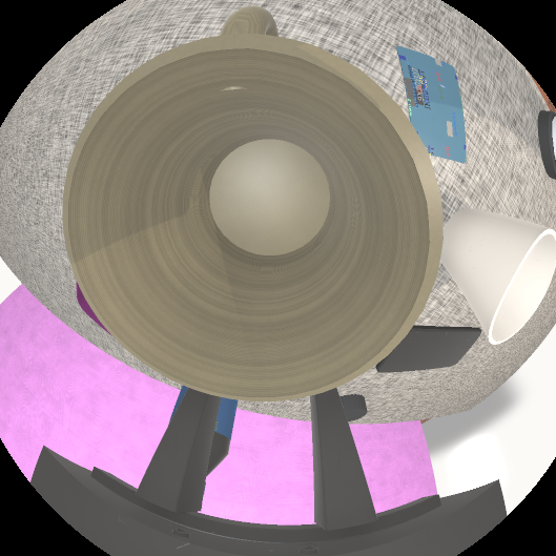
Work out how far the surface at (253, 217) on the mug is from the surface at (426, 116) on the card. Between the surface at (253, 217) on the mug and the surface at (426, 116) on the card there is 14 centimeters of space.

14 centimeters

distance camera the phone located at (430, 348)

17.4 centimeters

